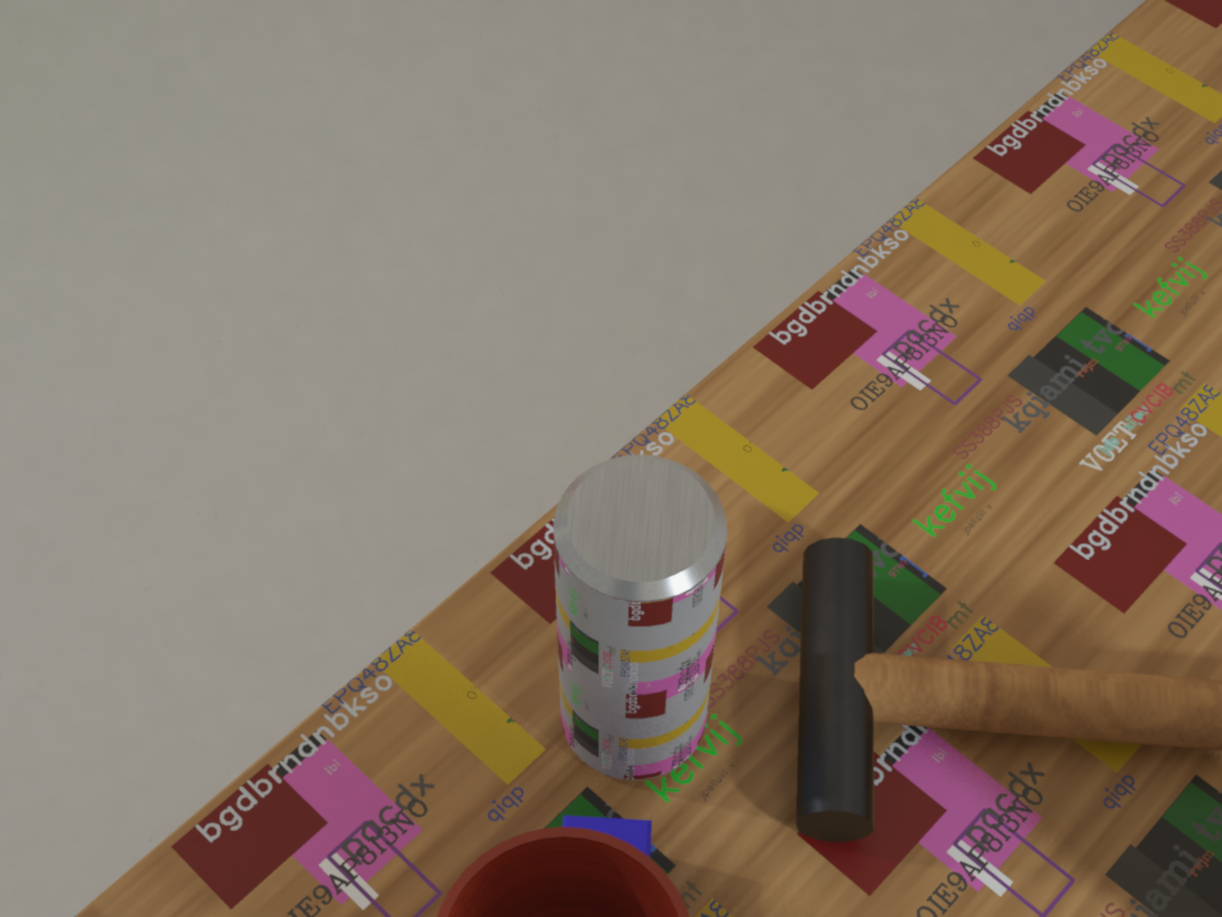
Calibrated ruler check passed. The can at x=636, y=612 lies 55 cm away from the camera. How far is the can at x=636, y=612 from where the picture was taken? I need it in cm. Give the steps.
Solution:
Distance from the camera = 55.0 cm, as given
There's nothing to calculate: the depth is 55.0 cm.
